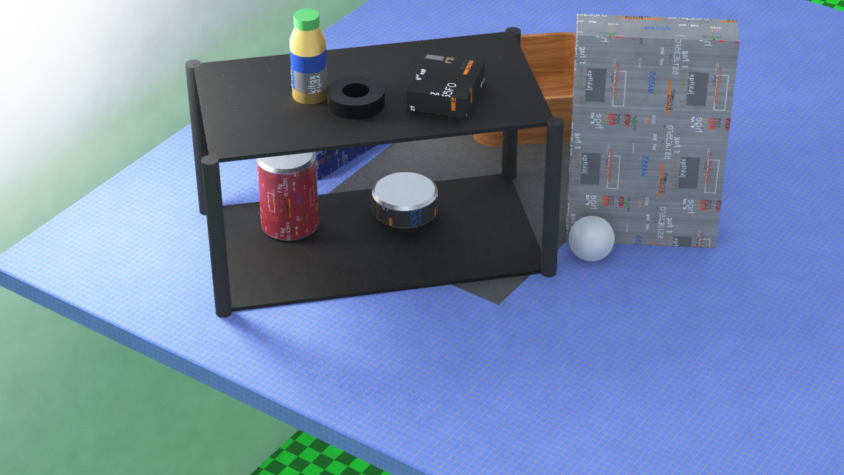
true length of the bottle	0.4 feet.
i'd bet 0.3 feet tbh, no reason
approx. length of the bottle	0.4 feet.
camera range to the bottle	6.8 feet.
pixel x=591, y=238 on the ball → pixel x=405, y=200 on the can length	0.8 feet.
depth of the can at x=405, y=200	7.4 feet.
